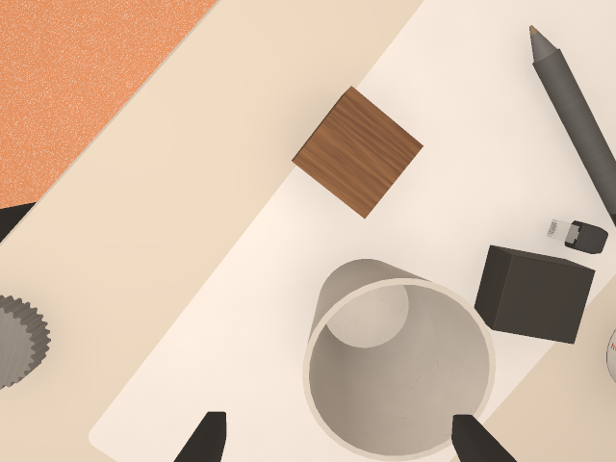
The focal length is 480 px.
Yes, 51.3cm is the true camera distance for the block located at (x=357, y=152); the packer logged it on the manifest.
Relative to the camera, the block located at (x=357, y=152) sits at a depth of 51.3cm.
